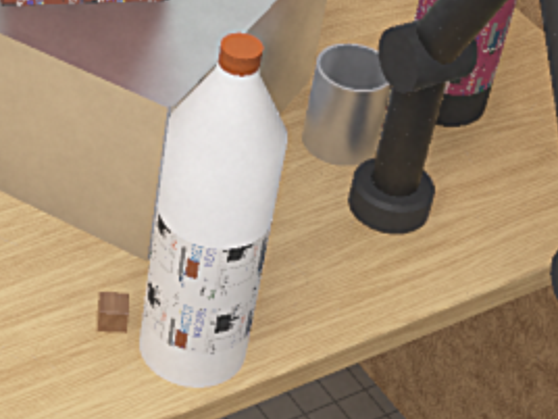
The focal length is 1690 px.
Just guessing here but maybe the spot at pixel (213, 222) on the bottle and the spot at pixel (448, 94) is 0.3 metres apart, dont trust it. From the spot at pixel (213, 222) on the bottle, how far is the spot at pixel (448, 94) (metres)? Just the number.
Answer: 0.5
